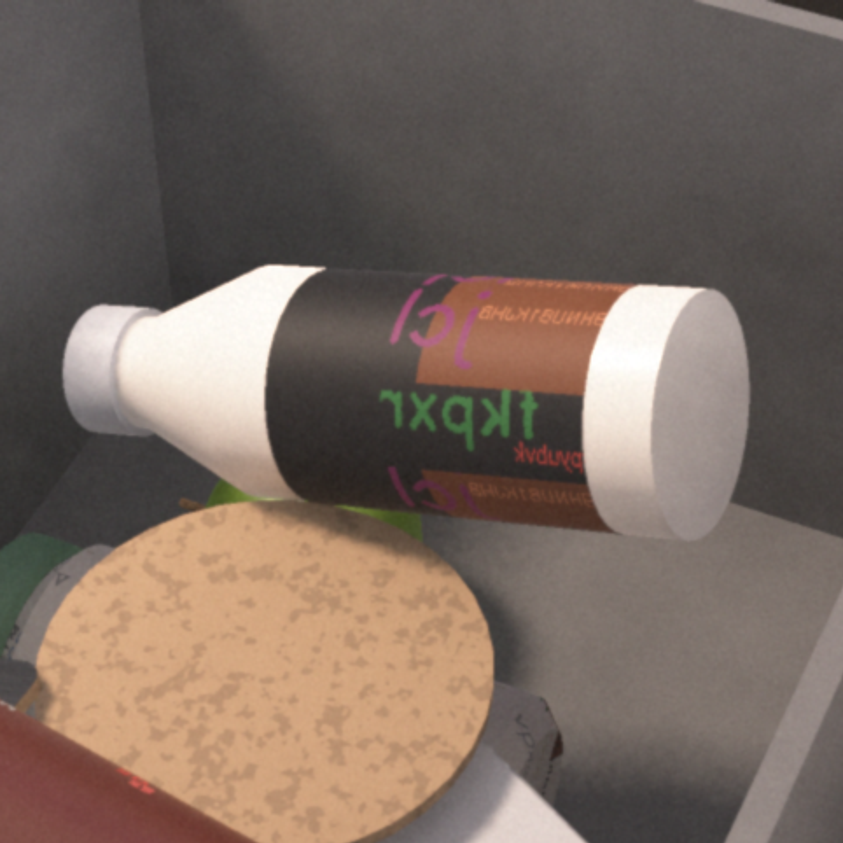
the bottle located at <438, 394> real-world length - 6 in
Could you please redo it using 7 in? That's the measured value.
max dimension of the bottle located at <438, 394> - 7 in
